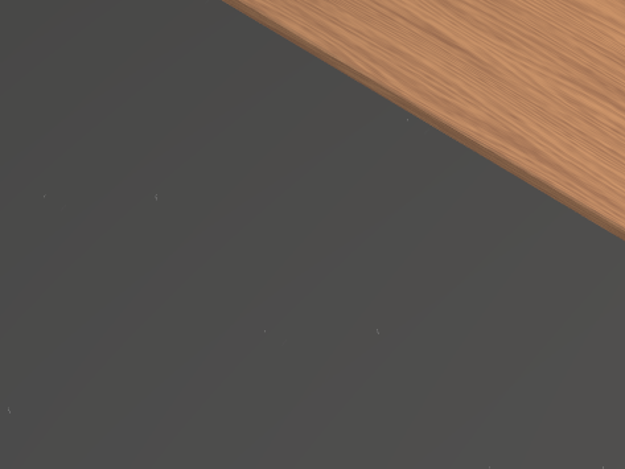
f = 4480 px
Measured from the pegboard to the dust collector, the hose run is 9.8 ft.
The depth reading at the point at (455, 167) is 15.2 ft.
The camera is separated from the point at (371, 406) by 15 ft.
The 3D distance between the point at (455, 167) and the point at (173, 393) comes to 1.2 ft.
